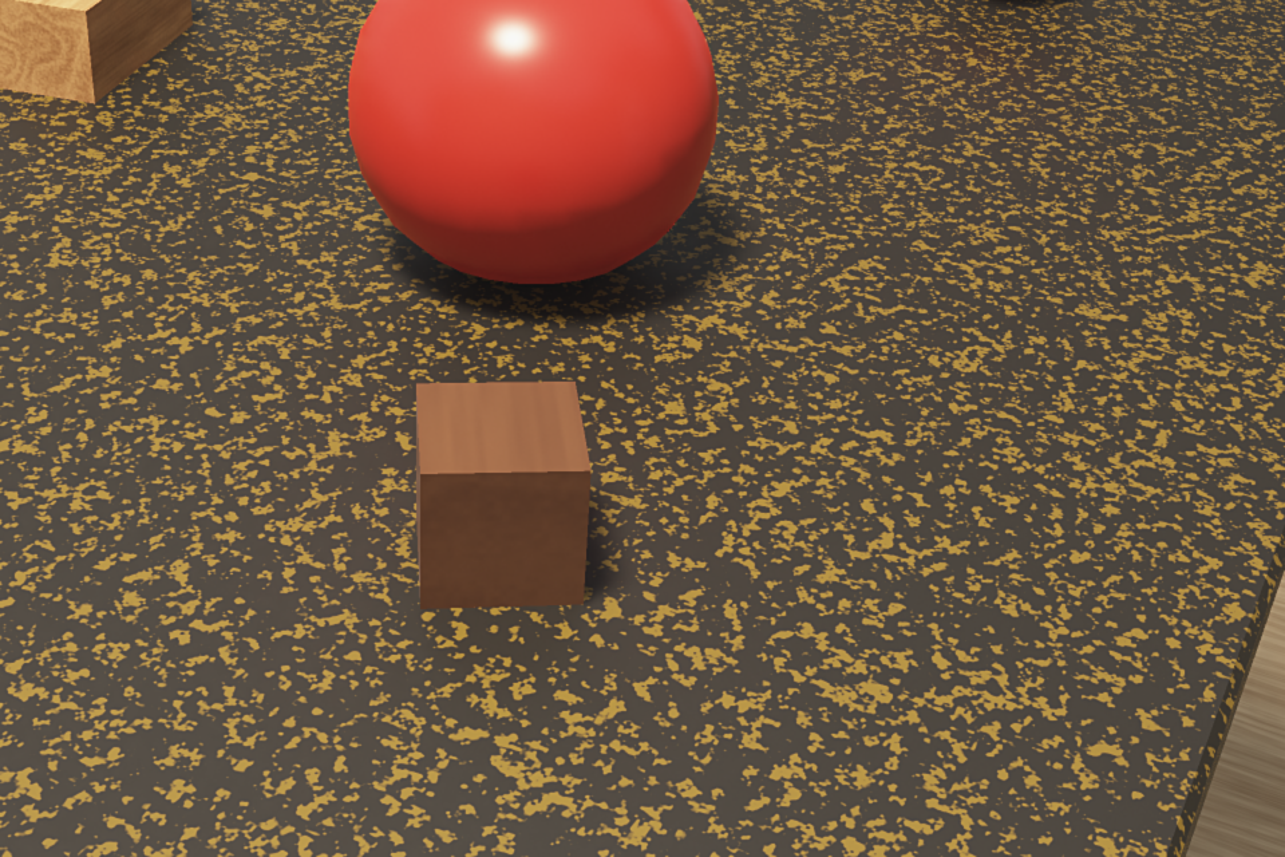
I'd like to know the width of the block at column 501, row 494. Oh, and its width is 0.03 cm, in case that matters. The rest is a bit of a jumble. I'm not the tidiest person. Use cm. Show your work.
0.03 cm can't be right, so I'll go by the picture.
Depth ≈ 33.3 cm
Endpoints: (416, 496), (589, 493)
Apparent span = √((589 − 416)² + (496 − 493)²) = 173 px
Focal length ≈ 1920 px
Physical span = depth × apparent span / focal length = 33.3 × 173 / 1920 = 3.0 cm
